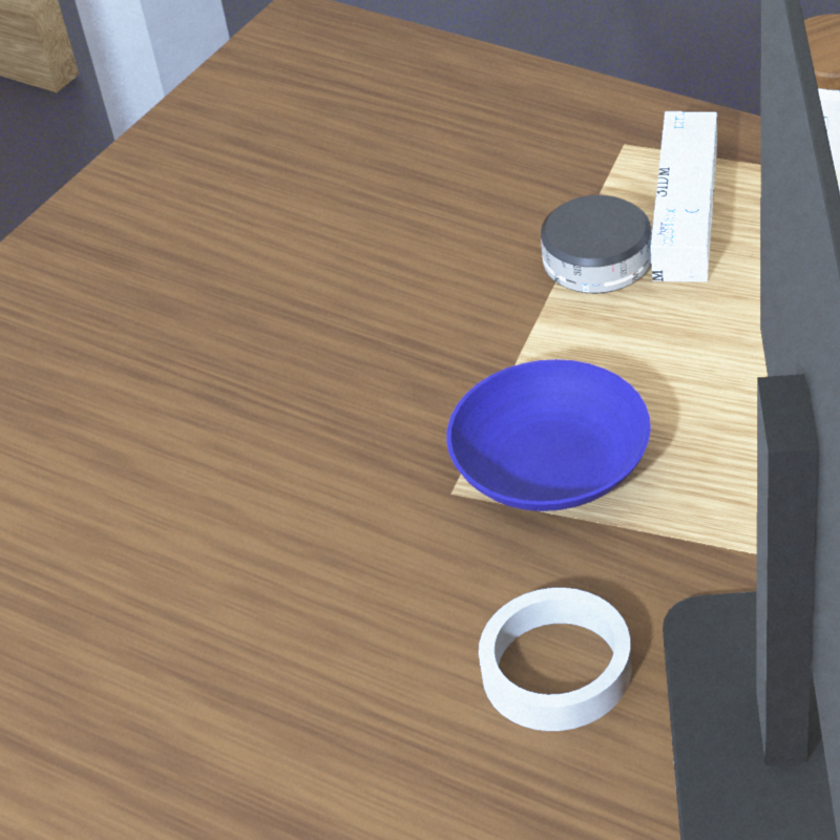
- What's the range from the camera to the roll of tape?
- Around 46.9 inches.
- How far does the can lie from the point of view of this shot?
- I'd say 58.4 inches.
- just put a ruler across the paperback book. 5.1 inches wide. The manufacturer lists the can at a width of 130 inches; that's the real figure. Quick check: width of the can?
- 130 inches can't be right. It looks like about 3.2 inches.
